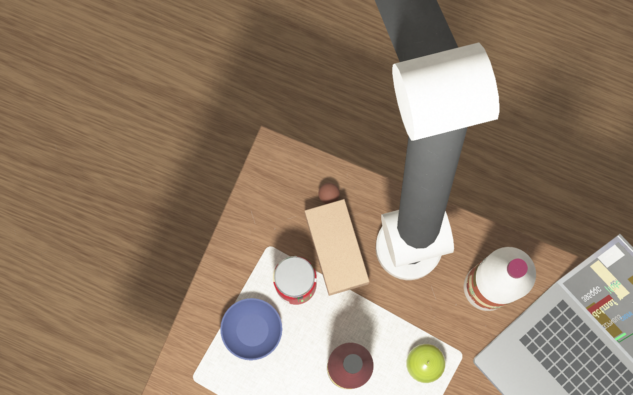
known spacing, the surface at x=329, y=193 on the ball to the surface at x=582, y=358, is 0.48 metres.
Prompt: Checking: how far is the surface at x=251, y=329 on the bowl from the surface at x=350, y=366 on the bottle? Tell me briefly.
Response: Straight line: 0.31 metres.

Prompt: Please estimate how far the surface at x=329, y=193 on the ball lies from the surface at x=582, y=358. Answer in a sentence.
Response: I get 0.48 metres.

